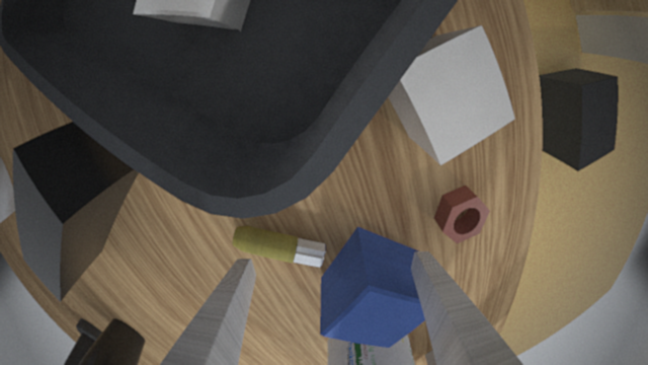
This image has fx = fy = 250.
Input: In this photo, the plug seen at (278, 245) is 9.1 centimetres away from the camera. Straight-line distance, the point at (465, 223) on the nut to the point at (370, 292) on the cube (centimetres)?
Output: roughly 5.4 centimetres
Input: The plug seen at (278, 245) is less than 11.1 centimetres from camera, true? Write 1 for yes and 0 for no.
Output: 1
